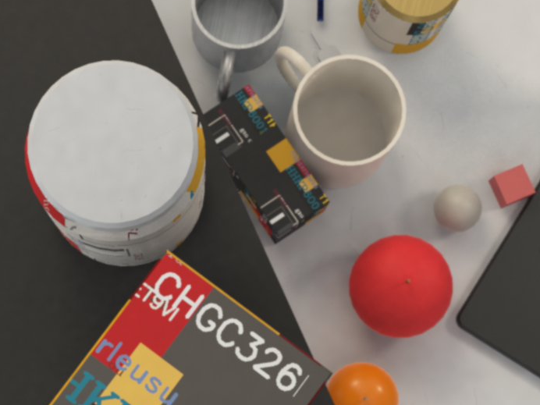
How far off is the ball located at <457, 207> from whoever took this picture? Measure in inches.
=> It's roughly 50 in from the lens.
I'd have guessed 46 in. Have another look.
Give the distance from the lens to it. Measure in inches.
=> Approximately 50 in.
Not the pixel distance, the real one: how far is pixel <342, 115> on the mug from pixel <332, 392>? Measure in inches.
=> It's about 9.4 in.
